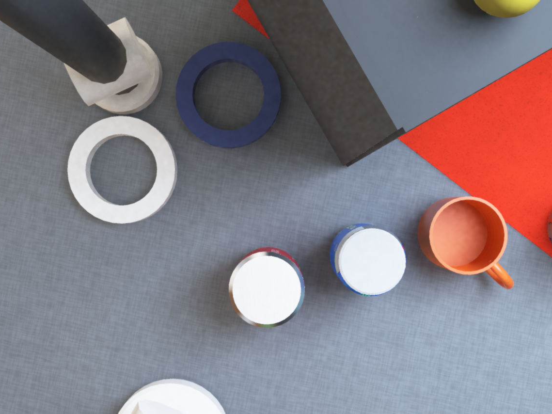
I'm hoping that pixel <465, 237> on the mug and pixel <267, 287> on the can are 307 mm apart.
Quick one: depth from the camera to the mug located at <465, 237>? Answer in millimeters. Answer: about 1010 mm
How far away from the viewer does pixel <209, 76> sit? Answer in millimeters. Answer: about 1016 mm
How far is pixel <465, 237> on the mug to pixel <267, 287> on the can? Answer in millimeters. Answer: about 242 mm
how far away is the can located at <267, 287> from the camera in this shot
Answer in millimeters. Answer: about 906 mm
